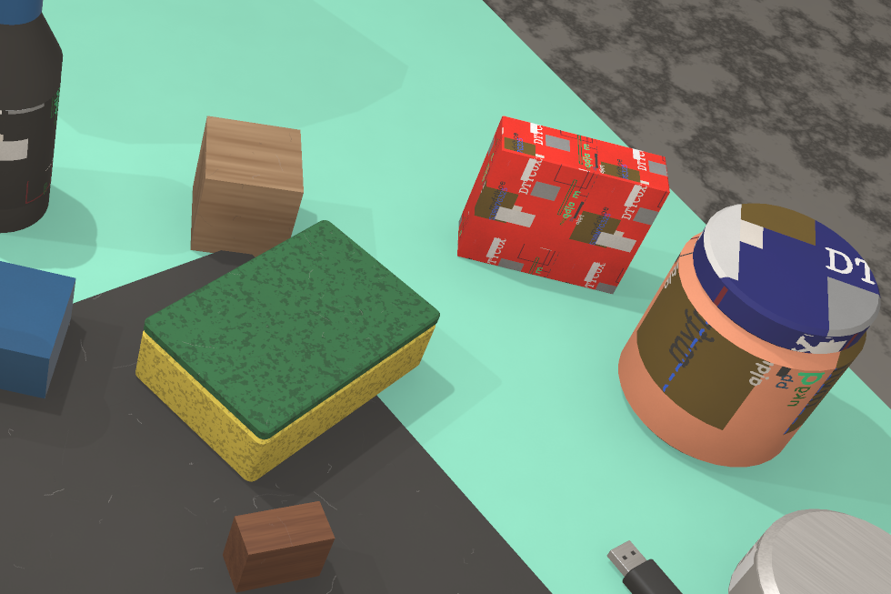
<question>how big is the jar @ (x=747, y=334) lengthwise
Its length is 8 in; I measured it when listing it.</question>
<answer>8 in.</answer>
